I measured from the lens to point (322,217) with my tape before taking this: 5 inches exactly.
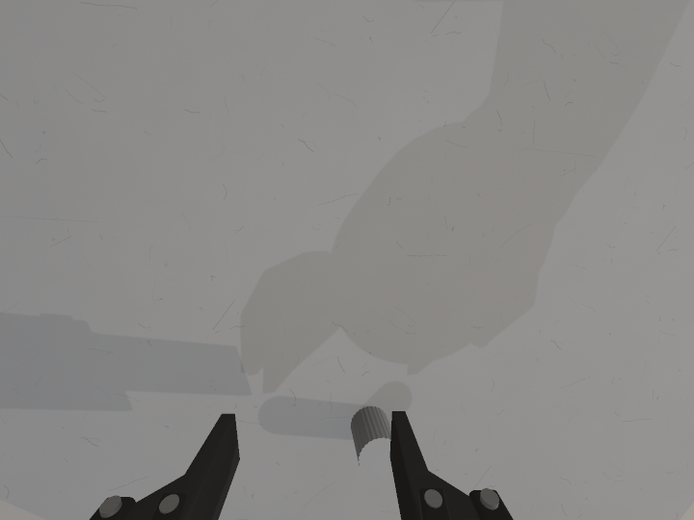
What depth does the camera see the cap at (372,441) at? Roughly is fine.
~5 inches
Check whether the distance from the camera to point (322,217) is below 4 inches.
no
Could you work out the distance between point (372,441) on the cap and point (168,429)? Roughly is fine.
~3 inches
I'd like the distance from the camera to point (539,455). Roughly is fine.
~6 inches
